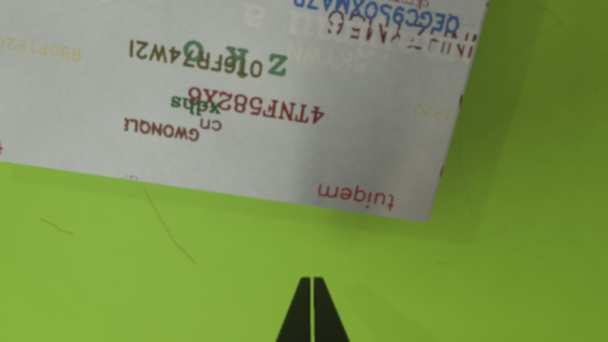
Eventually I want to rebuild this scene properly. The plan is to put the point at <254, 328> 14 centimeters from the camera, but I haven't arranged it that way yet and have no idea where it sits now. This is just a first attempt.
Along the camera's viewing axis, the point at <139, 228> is 16 centimeters out.
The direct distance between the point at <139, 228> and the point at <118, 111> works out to 6 centimeters.
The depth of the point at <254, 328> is 17 centimeters.
